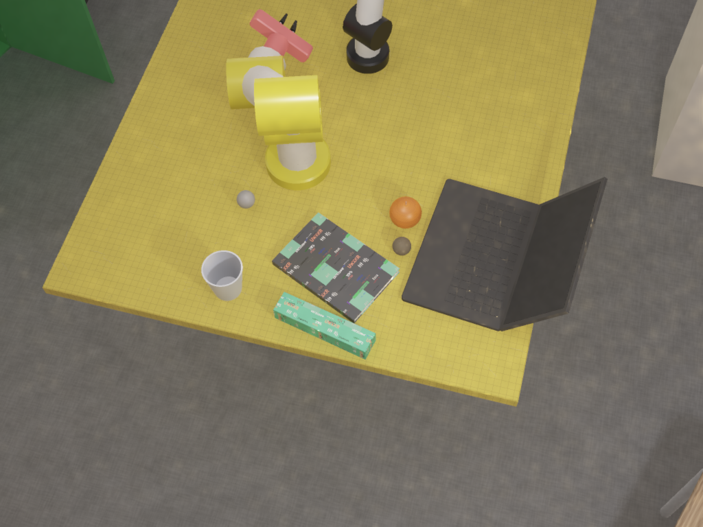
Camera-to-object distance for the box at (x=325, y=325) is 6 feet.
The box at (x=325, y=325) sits 6 feet from the camera.
